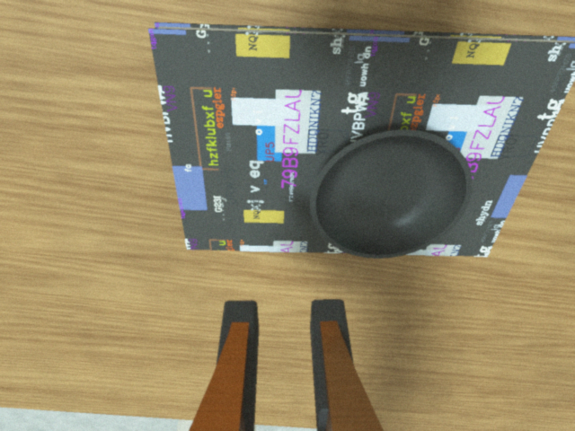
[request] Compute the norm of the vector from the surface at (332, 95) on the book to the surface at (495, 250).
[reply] around 16.3cm
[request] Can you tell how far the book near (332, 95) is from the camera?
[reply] around 18.8cm
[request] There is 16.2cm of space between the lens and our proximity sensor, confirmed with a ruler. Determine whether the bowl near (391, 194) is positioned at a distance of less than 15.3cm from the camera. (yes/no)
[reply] no
